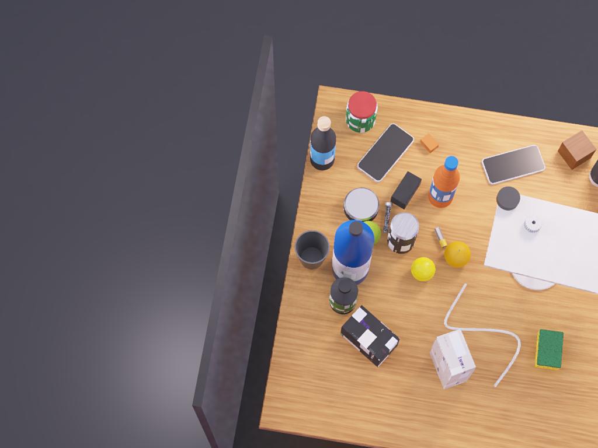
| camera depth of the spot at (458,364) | 274 cm. |
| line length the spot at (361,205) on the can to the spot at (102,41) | 151 cm. |
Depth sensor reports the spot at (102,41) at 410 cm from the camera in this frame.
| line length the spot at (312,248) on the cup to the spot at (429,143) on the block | 39 cm. |
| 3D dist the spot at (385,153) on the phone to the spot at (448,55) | 115 cm. |
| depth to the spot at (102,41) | 410 cm. |
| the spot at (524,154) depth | 303 cm. |
